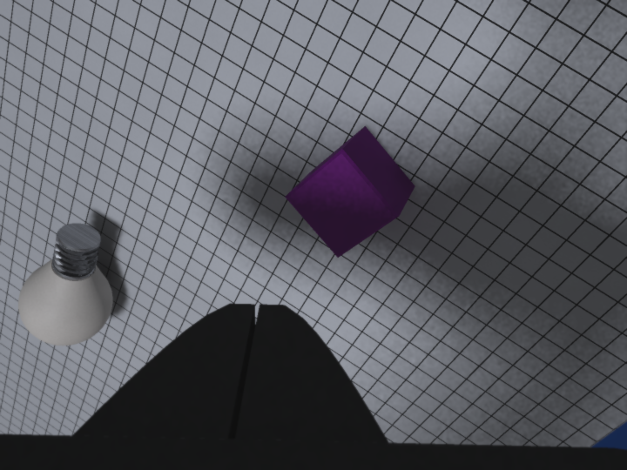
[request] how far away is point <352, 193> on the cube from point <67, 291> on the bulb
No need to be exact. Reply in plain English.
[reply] 5 in
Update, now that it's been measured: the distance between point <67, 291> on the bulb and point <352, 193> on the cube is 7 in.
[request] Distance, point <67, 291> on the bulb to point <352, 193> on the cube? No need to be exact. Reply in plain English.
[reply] It comes to 7 in.
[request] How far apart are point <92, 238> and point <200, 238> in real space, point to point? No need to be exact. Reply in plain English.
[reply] It comes to 2 in.
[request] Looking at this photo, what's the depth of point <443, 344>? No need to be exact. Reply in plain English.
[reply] It's 11 in away.
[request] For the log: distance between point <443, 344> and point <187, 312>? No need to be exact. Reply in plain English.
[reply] Straight line: 6 in.
